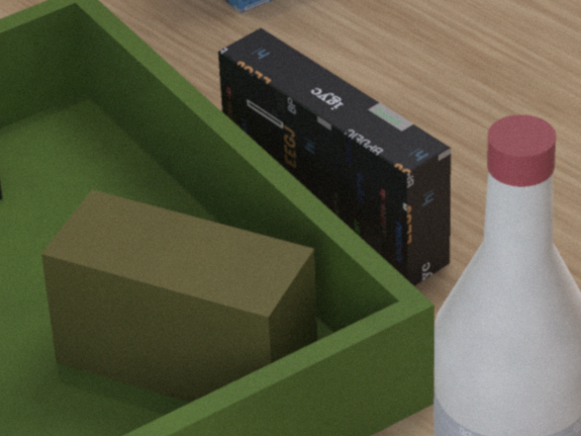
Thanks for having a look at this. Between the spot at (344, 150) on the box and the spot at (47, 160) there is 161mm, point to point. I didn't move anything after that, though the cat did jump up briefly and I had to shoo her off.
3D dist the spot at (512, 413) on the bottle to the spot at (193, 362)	200mm
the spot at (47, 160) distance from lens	1131mm
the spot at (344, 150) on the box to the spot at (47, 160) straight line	161mm
